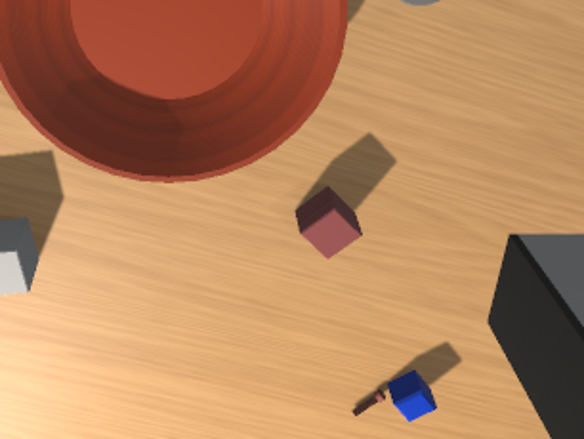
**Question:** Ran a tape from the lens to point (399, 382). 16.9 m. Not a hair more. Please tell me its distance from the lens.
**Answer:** About 16.9 inches, going by the photo. Is 16.9 m a typo?

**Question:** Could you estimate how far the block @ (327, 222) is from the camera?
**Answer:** ~13.7 inches

